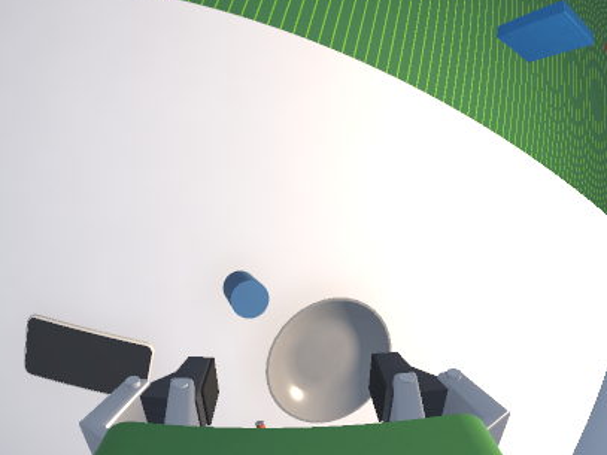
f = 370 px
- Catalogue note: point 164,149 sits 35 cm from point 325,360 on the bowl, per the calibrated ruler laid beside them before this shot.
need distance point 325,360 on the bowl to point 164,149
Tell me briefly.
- It's 35 cm, as stated.
